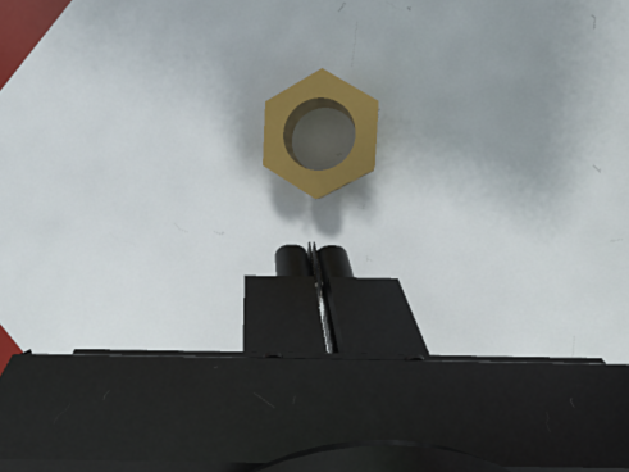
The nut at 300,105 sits 166 mm from the camera.
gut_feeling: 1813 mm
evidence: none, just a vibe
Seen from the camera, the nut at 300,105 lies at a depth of 166 mm.
